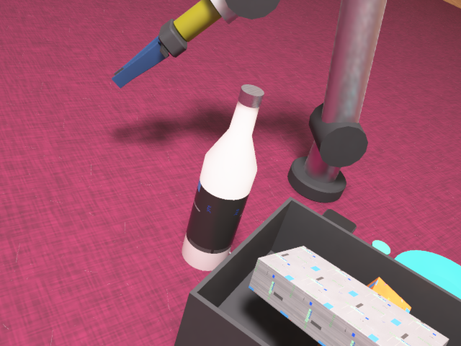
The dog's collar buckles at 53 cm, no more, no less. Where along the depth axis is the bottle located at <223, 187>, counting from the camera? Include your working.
Physical size ~ 7.2 cm
Edges: (202, 171), (252, 184)
Apparent size = sqrt((252 - 202)**2 + (184 - 171)**2) = 52 px
Focal length ~ 440 px
Distance = focal length * physical size / apparent size = 440 * 7.2 / 52 = 60.9 cm
